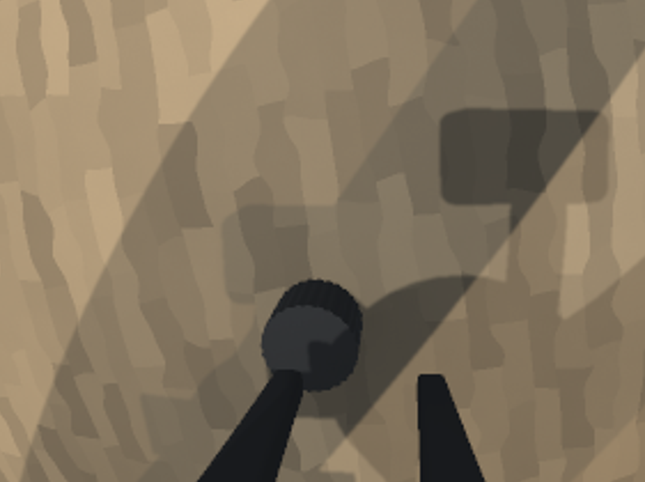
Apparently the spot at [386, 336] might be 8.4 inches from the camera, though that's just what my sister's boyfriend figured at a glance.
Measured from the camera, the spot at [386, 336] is 6.6 inches away.
